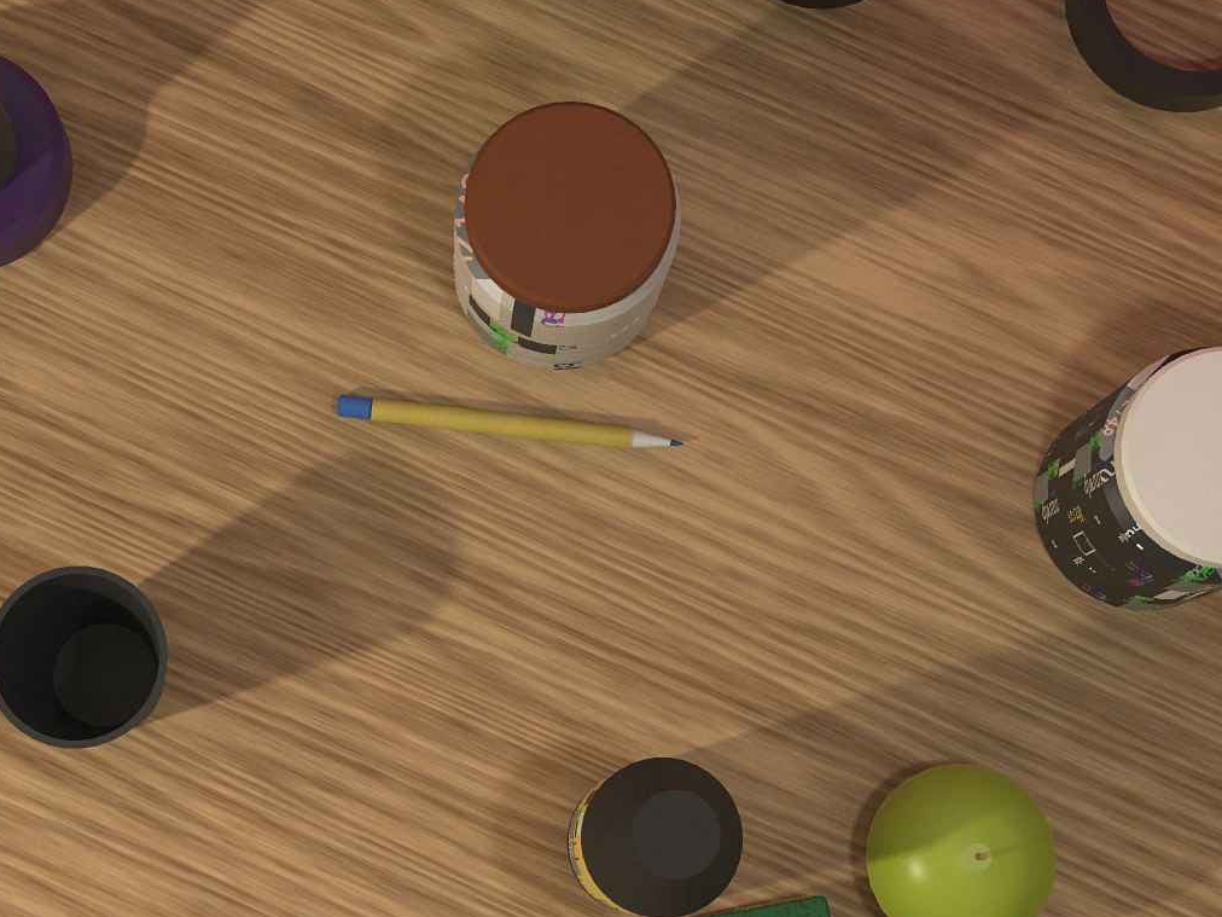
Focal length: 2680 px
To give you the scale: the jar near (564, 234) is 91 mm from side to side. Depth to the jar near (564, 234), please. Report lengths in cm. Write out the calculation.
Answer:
Real size = 9.1 cm (from the question)
Endpoints: (454, 232), (677, 238)
Size in pixels = sqrt((677 - 454)**2 + (238 - 232)**2) = 223 px
Distance = focal length * real size / size in pixels = 2680 * 9.1 / 223 = 109.4 cm
